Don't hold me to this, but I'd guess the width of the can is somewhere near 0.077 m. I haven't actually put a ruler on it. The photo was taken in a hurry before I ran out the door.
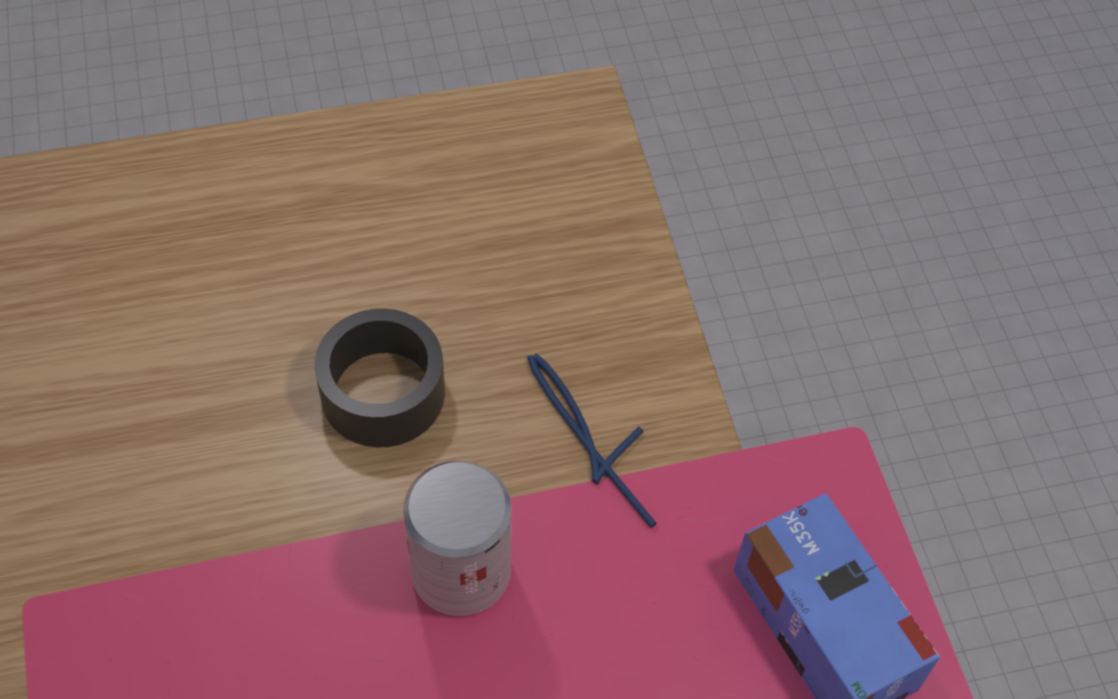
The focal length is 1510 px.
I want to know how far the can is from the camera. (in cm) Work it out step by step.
Actual span ≈ 7.1 cm
Opposite edges: (406, 538), (510, 538)
Span in pixels = 510 − 406 = 104 px
Depth = focal length × actual span ÷ span in pixels = 1510 × 7.1 ÷ 104 = 103.1 cm
